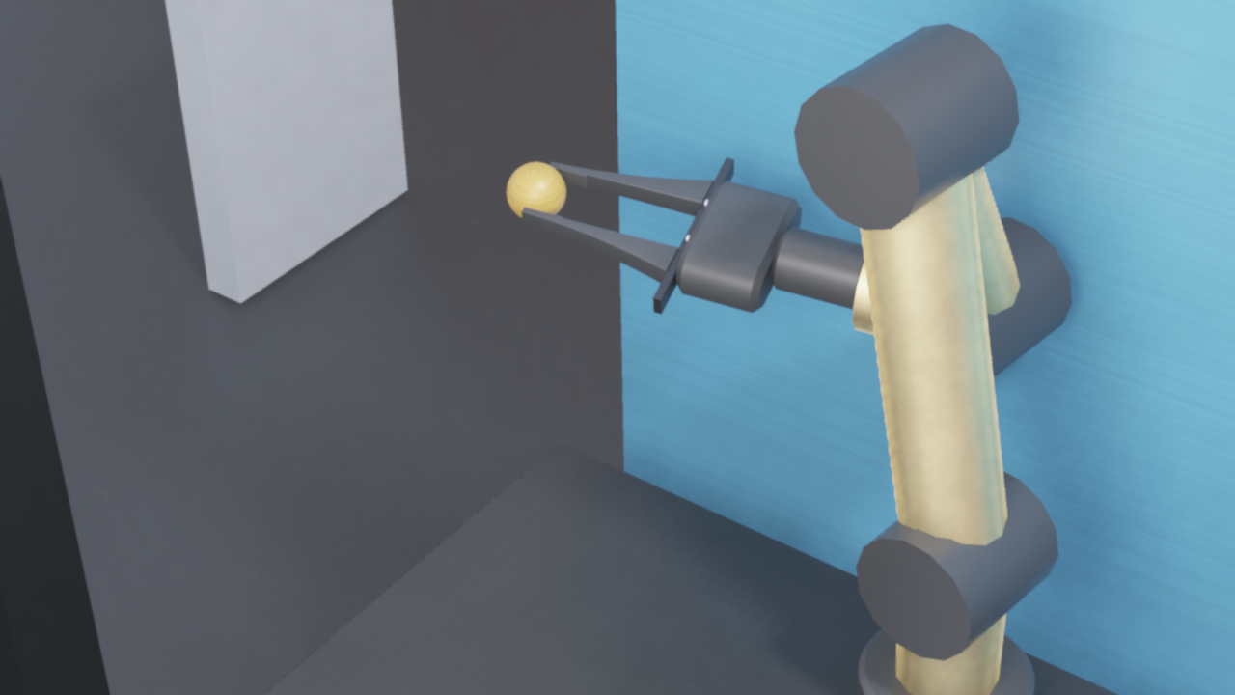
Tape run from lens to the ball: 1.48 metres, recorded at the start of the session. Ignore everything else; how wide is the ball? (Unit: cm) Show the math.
Depth ≈ 148.0 cm (given)
Endpoints: (506, 191), (564, 186)
Apparent size = √((564 - 506)² + (191 - 186)²) = 58 px
Focal length ≈ 2230 px
Real size = depth · apparent size / focal length = 148.0 · 58 / 2230 = 3.8 cm
